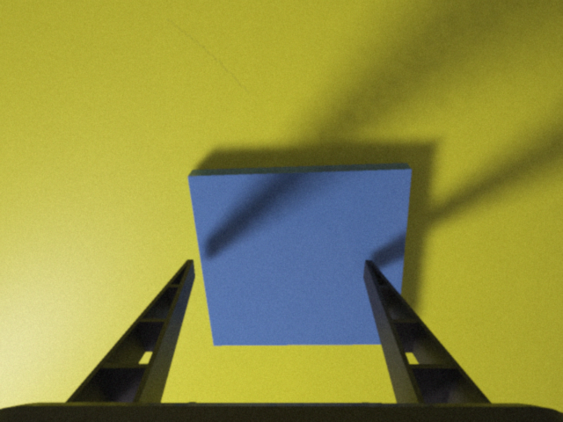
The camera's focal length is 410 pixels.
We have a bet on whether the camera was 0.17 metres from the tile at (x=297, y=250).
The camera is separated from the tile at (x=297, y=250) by 0.163 metres.
